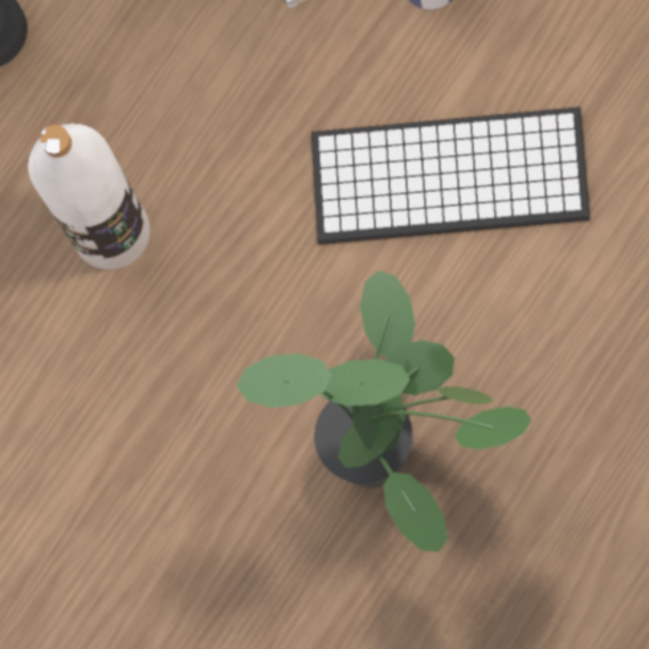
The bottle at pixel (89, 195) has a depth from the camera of 295cm.
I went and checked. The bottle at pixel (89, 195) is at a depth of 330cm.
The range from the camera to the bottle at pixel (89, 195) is 330cm.
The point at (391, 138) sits 354cm from the camera.
